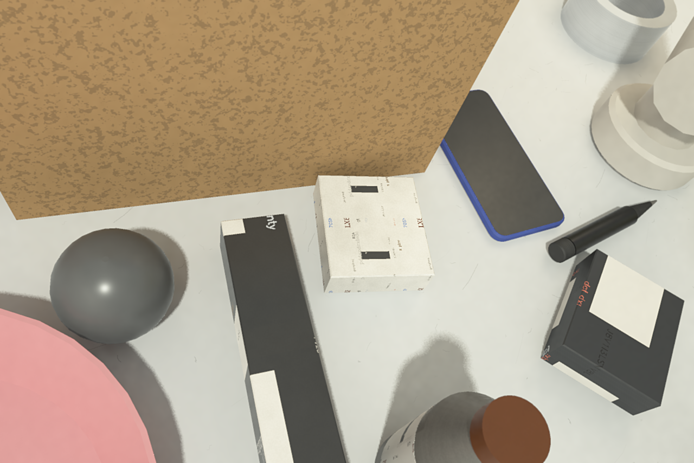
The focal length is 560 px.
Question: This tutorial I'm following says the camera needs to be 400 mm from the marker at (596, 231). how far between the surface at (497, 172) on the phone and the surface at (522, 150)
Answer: ~39 mm

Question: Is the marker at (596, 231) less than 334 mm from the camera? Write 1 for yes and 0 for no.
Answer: 0

